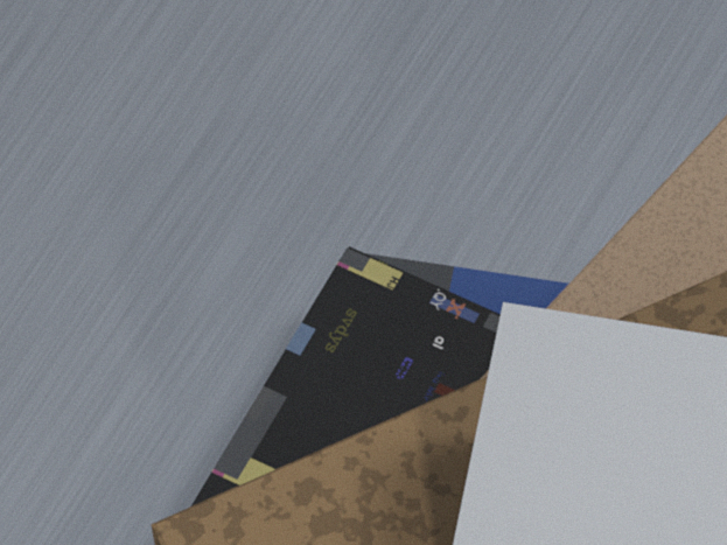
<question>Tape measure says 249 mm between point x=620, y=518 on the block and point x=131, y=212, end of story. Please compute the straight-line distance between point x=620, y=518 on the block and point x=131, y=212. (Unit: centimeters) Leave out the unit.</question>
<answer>24.9</answer>
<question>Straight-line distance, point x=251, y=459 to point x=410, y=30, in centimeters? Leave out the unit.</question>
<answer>13.5</answer>
